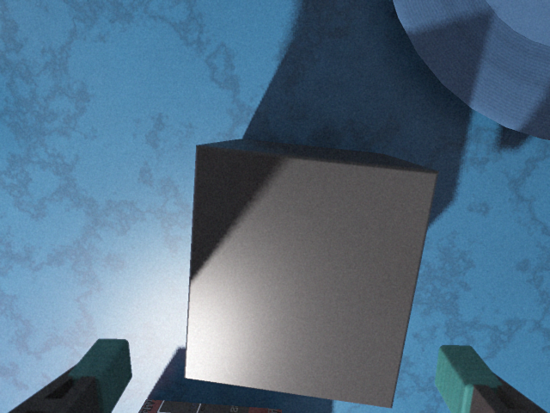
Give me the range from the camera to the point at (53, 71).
About 177 mm.
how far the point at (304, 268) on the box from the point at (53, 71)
About 160 mm.
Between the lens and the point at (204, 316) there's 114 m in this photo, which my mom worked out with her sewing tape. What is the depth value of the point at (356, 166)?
About 100 mm.
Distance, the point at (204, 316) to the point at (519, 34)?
About 170 mm.
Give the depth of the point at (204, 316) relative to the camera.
About 114 mm, going by the photo. Is 114 m a typo?
